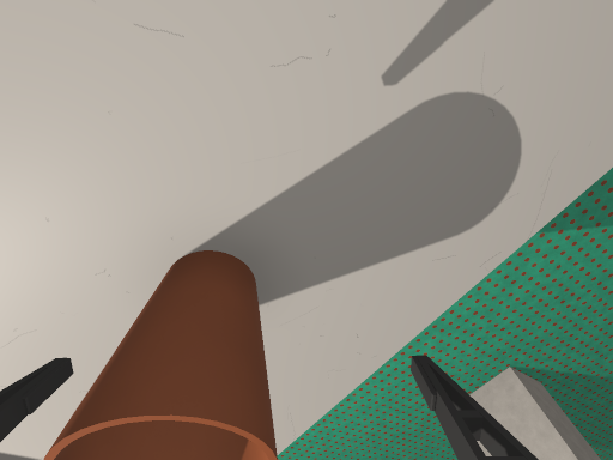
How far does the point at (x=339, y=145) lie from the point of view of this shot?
It's 180mm away.
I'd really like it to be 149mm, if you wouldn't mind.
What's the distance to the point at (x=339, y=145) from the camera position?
Roughly 180mm from the viewpoint.
